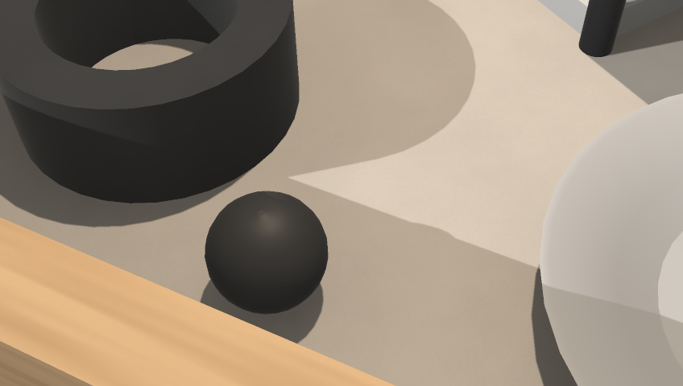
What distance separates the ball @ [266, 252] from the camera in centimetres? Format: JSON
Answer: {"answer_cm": 26.2}
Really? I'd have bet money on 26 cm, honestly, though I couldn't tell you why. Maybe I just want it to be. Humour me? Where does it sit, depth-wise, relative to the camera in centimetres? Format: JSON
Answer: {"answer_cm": 26.2}
